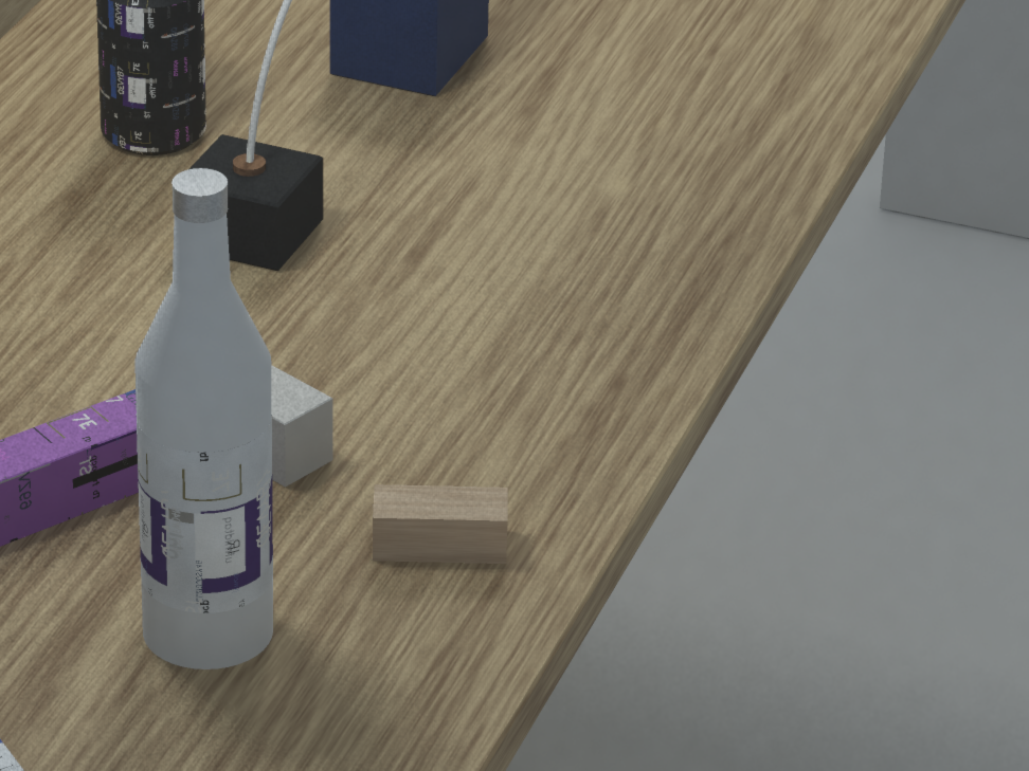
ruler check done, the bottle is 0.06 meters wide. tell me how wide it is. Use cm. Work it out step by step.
Physical size ≈ 6.0 cm (as stated)
There's nothing to calculate: the width is 6.0 cm.
